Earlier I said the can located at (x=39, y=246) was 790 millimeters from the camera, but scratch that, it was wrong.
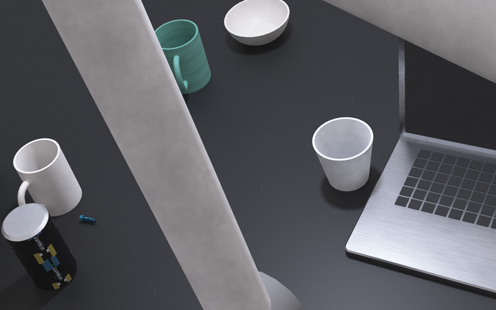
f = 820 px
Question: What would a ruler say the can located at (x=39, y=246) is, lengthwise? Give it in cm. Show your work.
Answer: Distance ~ 113.3 cm
Endpoints: (15, 208), (65, 285)
Apparent size = sqrt((65 - 15)**2 + (285 - 208)**2) = 92 px
True size = distance * apparent size / focal length = 113.3 * 92 / 820 = 12.7 cm
